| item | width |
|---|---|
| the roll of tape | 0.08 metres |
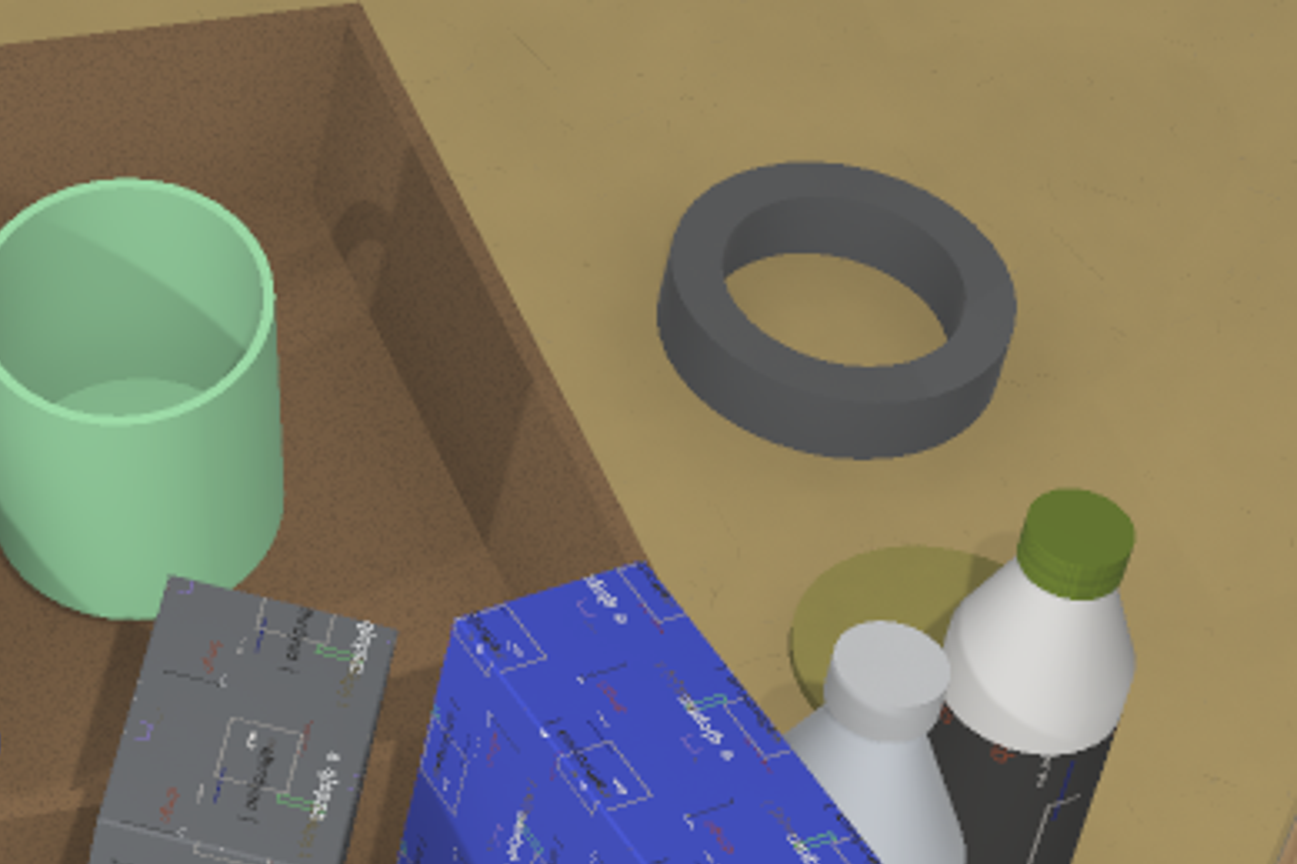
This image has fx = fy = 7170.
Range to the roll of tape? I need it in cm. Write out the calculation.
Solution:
Physical size = 8.0 cm (from the question)
Edge pixels: (667, 260), (1002, 361)
Size in pixels = √((1002 - 667)² + (361 - 260)²) = 350 px
Distance = focal length · physical size / size in pixels = 7170 · 8.0 / 350 = 163.9 cm
